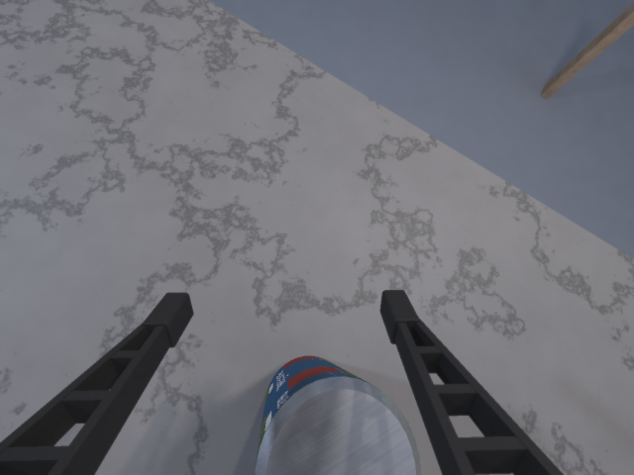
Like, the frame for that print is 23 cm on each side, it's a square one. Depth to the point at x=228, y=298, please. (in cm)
23.3

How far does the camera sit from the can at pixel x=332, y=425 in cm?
10.7

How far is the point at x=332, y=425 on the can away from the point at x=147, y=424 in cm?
16.8

